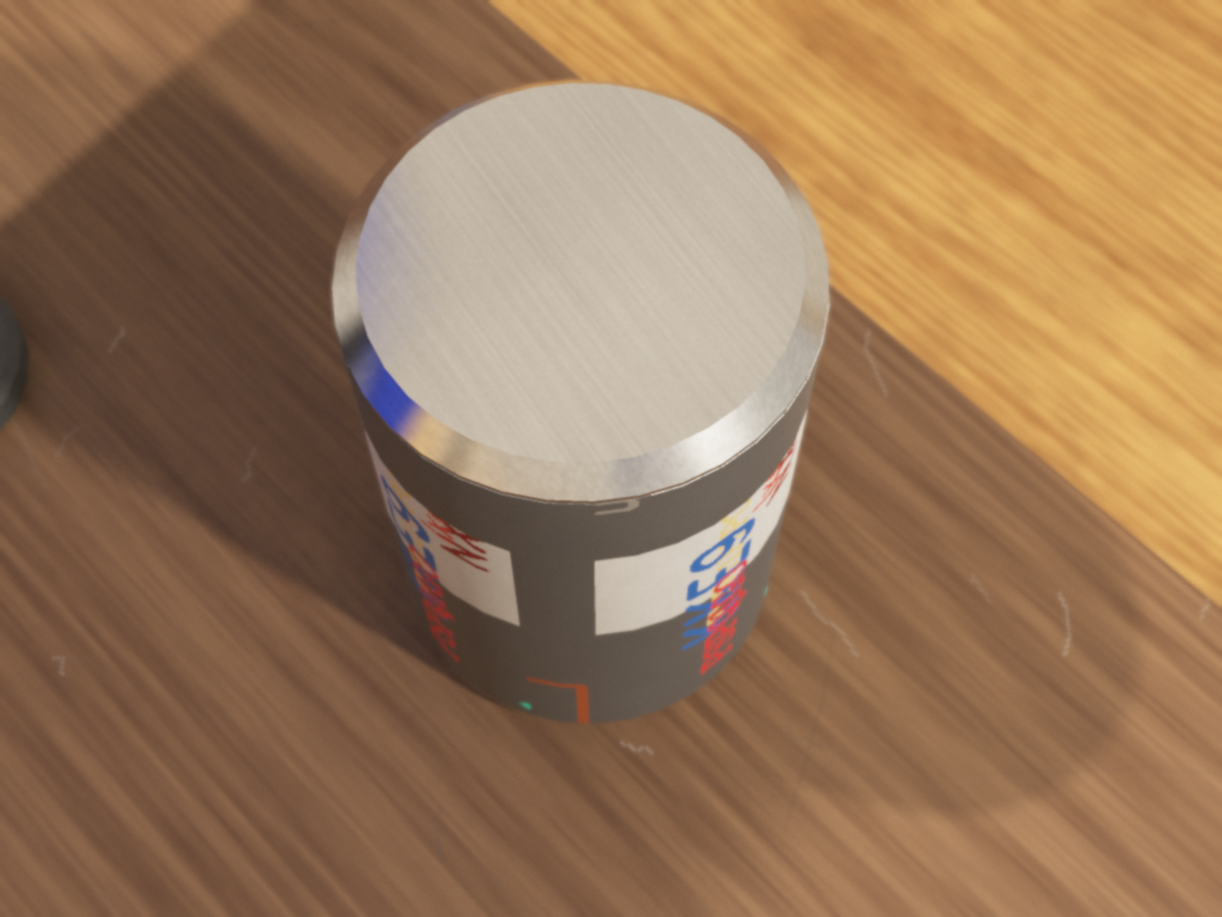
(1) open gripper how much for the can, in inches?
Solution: 2.8
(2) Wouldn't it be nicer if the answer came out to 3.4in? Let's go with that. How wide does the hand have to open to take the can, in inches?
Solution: 2.8
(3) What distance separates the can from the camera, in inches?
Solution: 9.3
